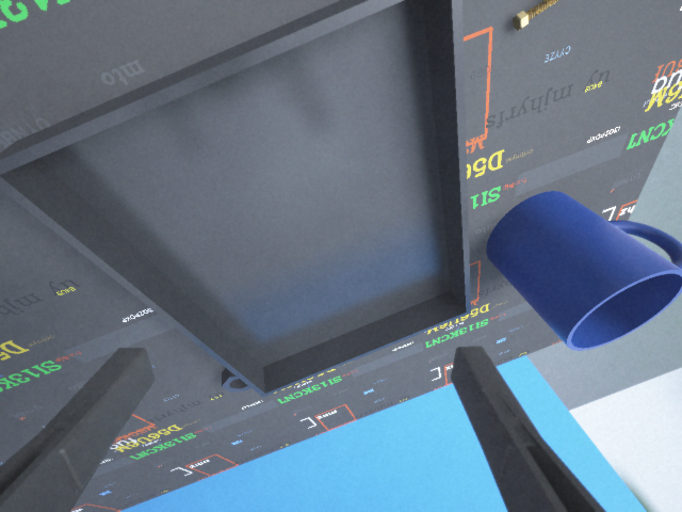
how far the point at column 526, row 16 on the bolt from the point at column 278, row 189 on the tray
14.6 cm
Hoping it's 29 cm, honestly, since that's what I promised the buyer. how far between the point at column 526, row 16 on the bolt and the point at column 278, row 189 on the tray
14.6 cm
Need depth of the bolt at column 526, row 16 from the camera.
14.8 cm
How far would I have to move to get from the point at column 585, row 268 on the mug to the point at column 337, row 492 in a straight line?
55.2 cm
